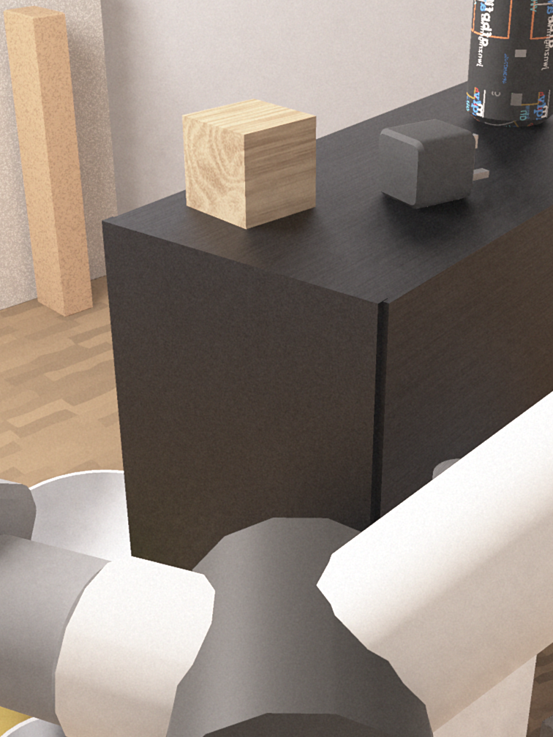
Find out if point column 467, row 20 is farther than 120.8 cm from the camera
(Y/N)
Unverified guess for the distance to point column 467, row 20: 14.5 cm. Y.
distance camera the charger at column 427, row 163 Its depth is about 63 cm.
